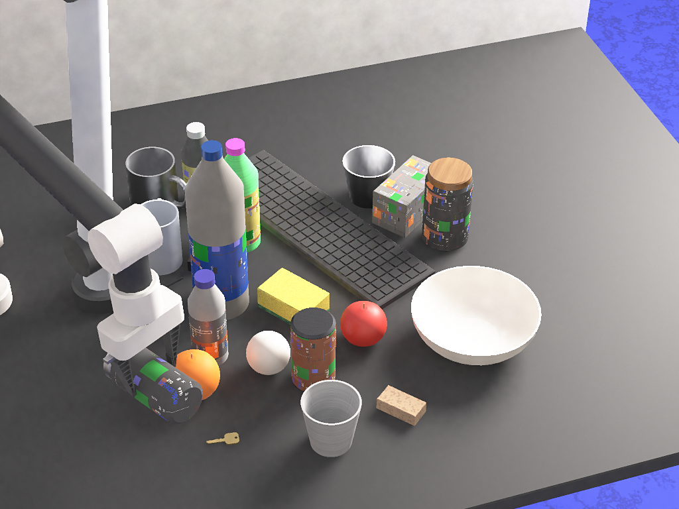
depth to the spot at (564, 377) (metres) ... 2.2
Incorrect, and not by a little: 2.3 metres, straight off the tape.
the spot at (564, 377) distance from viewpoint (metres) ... 2.3
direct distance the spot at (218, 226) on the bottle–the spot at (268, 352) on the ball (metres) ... 0.2
